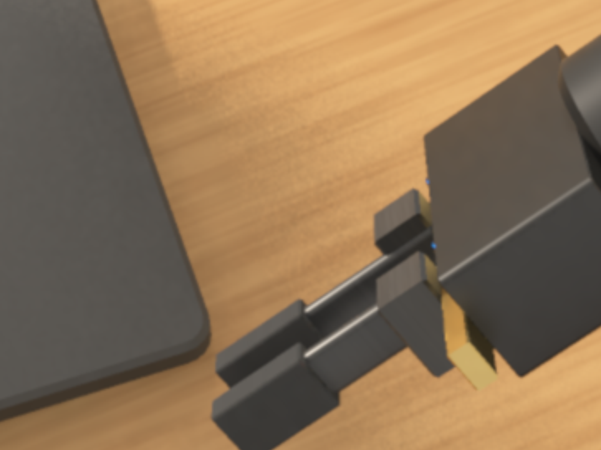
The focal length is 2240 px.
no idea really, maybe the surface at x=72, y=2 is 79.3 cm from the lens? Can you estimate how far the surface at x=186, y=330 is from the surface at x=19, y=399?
5.2 cm

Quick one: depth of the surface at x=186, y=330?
65.1 cm

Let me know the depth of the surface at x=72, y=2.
70.8 cm

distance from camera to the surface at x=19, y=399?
64.2 cm

